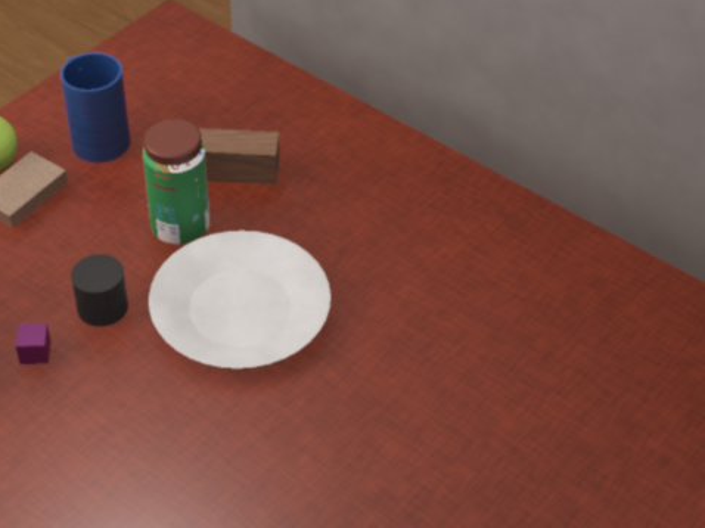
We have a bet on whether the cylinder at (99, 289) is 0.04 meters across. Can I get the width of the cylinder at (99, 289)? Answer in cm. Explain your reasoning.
Distance ≈ 131.2 cm
Edge pixels: (74, 294), (124, 286)
Size in pixels = √((124 − 74)² + (294 − 286)²) = 51 px
Focal length ≈ 1330 px
Real size = distance × size in pixels ÷ focal length = 131.2 × 51 ÷ 1330 = 5.0 cm
